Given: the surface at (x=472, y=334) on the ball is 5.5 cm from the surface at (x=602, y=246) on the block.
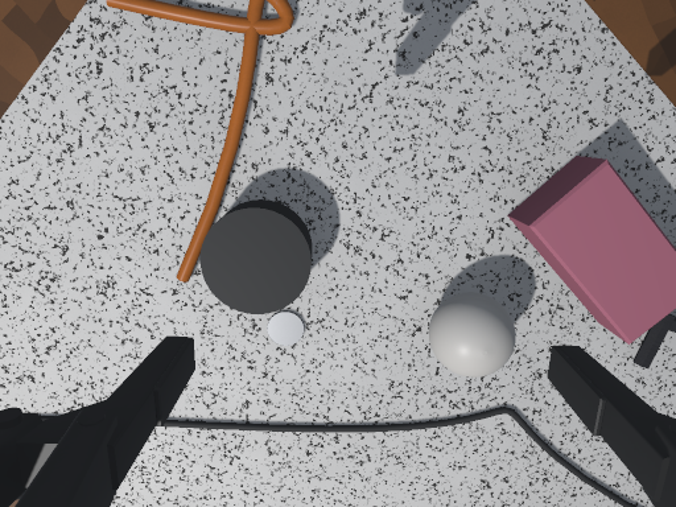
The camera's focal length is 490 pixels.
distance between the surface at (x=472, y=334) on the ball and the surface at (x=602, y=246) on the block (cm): 5.5
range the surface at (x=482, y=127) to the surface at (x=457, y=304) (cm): 6.6
